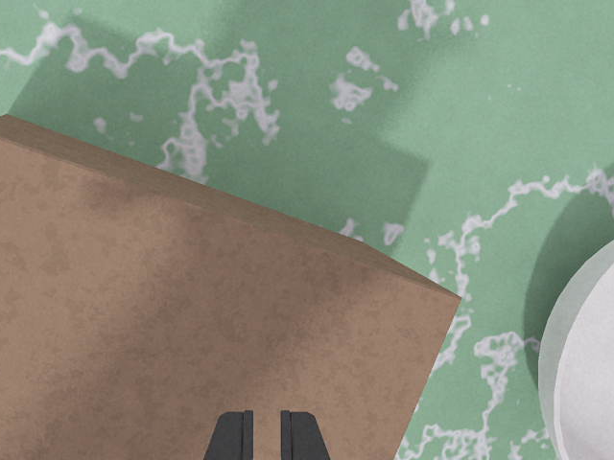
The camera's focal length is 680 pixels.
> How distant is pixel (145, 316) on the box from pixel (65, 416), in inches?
approximately 1.5 in
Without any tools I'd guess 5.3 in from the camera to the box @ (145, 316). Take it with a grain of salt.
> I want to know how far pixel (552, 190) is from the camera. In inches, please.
approximately 13.6 in
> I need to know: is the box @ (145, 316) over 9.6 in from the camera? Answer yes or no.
no
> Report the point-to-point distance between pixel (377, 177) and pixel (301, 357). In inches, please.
approximately 4.7 in
